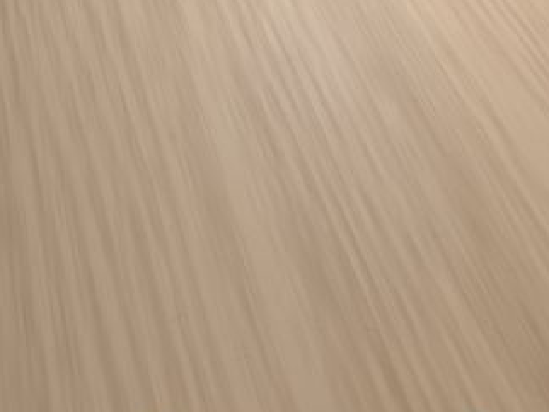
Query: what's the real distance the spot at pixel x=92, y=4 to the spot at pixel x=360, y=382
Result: roughly 333 millimeters
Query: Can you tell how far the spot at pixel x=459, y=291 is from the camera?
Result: roughly 353 millimeters
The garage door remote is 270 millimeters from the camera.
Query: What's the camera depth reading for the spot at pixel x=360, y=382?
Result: roughly 331 millimeters
